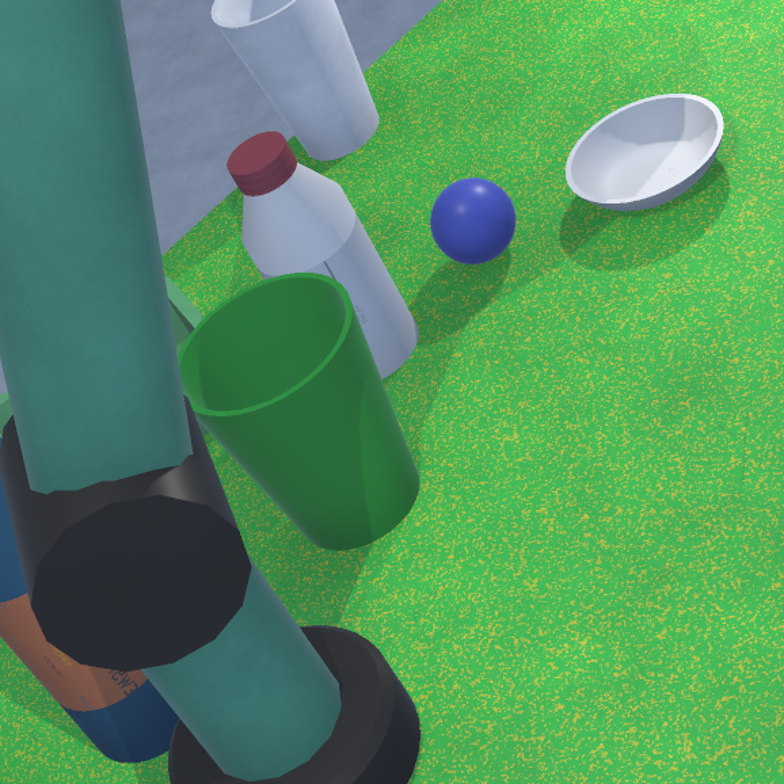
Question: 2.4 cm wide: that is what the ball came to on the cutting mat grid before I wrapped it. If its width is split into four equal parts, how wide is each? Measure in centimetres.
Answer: 0.6

